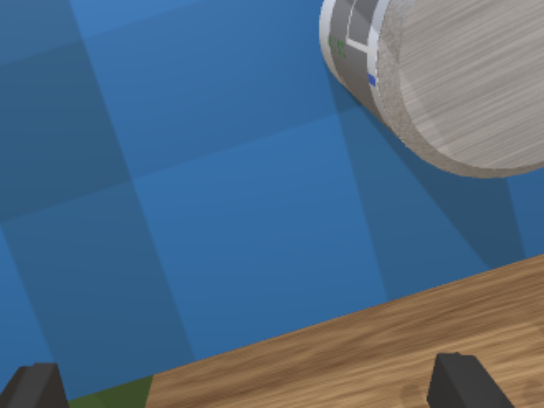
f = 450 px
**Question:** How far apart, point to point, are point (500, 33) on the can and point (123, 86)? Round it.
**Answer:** I get 17 centimeters.

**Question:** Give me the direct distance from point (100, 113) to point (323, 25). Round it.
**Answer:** I get 12 centimeters.

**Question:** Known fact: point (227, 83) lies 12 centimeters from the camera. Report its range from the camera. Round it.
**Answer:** 12 centimeters from the camera.

